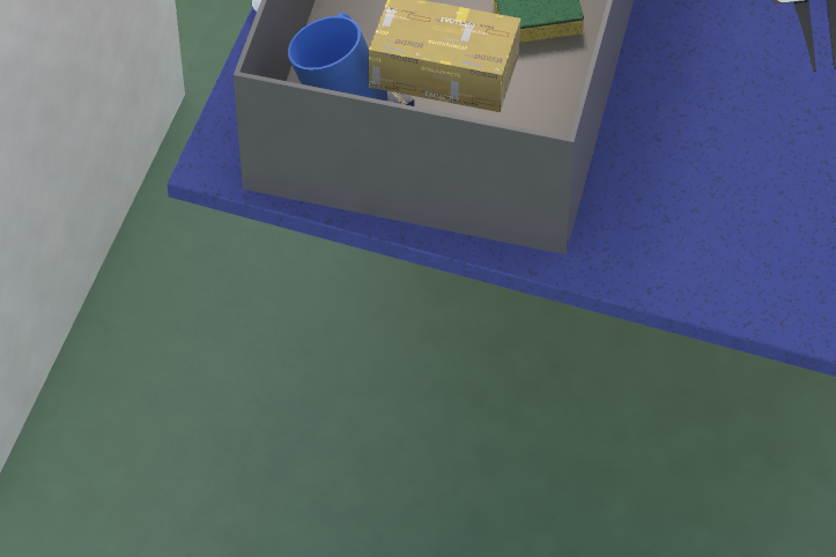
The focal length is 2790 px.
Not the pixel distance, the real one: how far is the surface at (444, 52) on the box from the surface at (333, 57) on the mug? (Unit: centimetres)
Approx. 17 cm.
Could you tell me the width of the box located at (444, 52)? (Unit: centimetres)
Approx. 11 cm.
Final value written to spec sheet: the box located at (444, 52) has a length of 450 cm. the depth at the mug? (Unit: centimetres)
Approx. 335 cm.
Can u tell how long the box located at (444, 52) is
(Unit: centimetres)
About 17 cm, going by the photo. Is 450 cm a typo?
